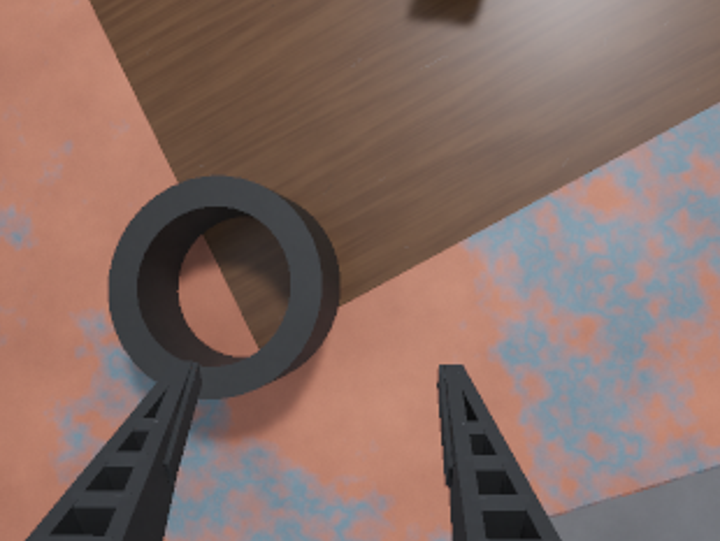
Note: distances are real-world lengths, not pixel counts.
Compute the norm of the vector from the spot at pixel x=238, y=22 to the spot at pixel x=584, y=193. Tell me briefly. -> Straight line: 21.3 centimetres.
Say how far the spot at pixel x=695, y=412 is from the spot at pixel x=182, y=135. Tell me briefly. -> 30.6 centimetres
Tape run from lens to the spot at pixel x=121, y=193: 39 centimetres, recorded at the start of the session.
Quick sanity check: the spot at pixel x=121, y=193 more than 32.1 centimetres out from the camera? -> yes
